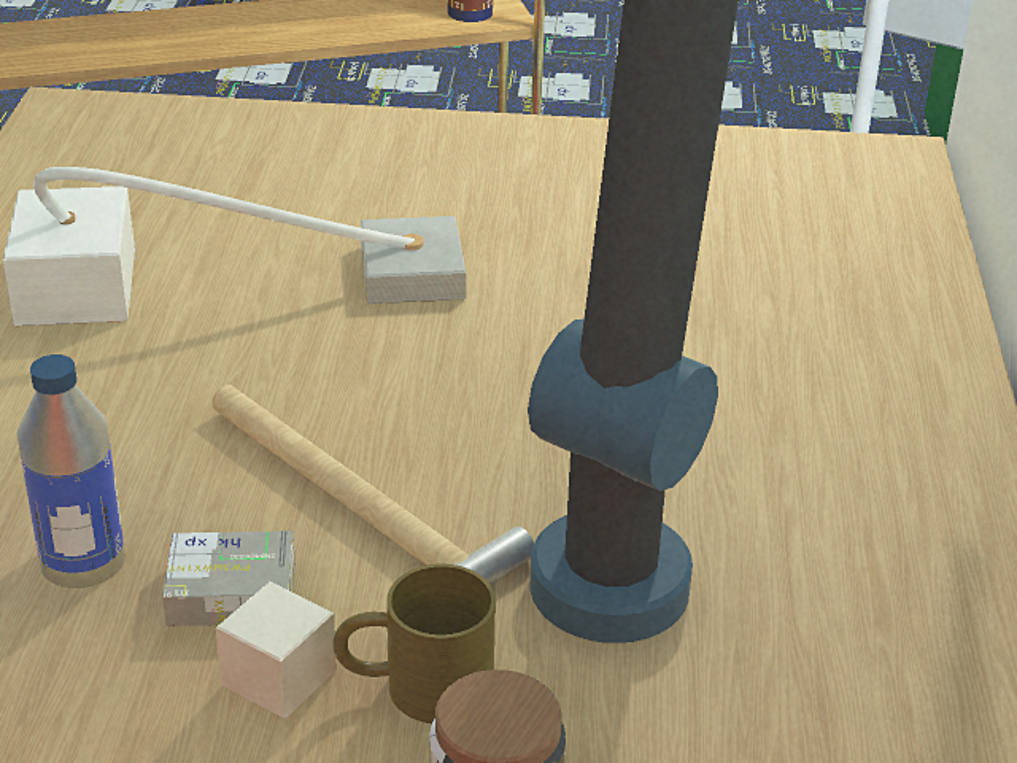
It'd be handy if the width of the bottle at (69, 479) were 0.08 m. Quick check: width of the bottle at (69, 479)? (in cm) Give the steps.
Depth ~ 122.9 cm
Edges: (24, 477), (111, 464)
Size in pixels = sqrt((111 - 24)**2 + (477 - 464)**2) = 88 px
Focal length ~ 1750 px
Physical size = depth * size in pixels / focal length = 122.9 * 88 / 1750 = 6.2 cm
